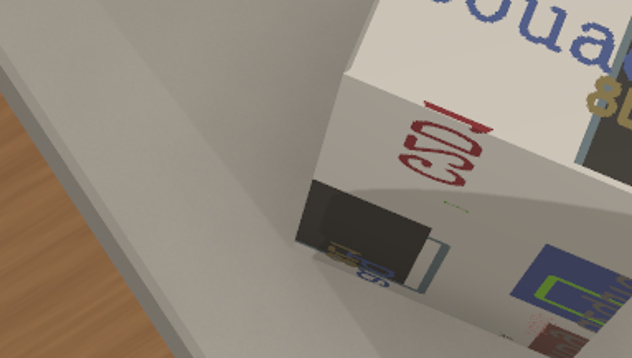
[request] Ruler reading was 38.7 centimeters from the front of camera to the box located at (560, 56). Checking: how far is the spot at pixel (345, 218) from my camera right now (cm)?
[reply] ~46.3 centimeters
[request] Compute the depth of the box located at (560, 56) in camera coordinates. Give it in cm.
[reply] 38.7 centimeters
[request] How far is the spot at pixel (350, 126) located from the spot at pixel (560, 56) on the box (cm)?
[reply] ~4.1 centimeters
